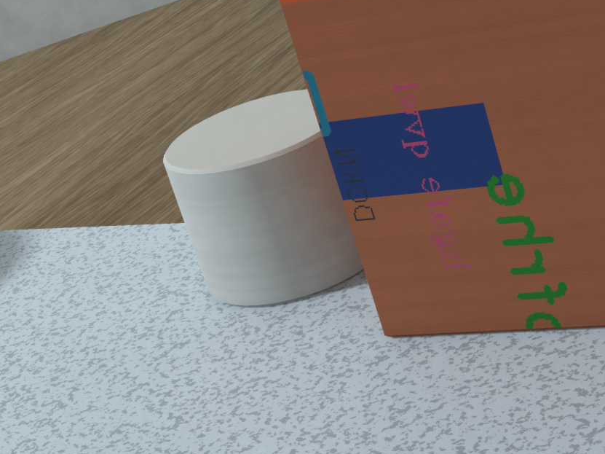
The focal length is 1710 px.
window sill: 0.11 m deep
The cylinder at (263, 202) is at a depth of 0.318 m.
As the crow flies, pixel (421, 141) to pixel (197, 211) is 0.063 m.
